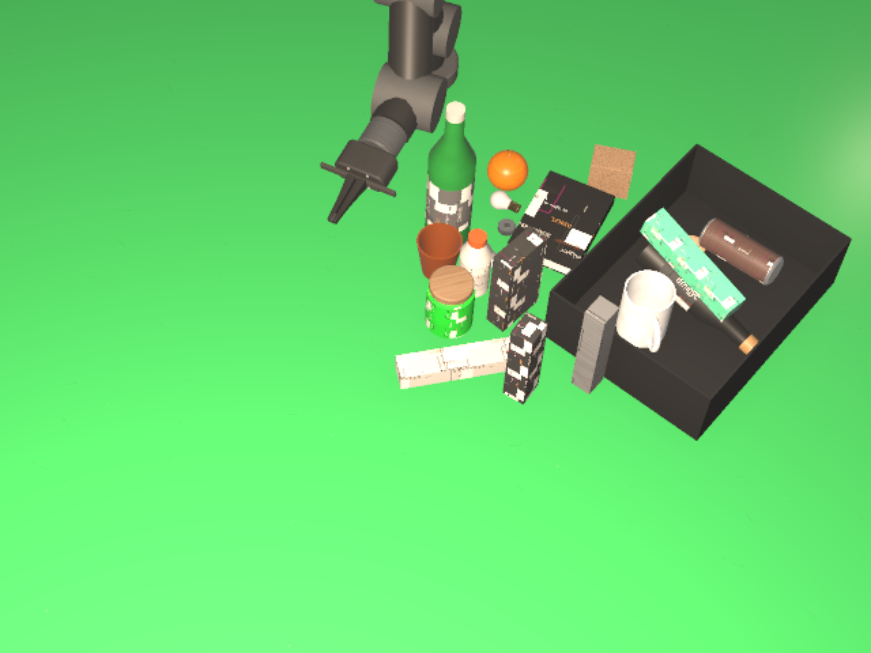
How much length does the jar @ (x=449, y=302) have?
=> 0.12 m.
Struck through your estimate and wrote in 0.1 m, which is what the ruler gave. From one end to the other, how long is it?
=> 0.1 m.
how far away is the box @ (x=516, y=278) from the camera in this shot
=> 2.1 m.
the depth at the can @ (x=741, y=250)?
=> 2.2 m.
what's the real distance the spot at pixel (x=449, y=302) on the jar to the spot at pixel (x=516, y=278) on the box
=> 0.09 m.
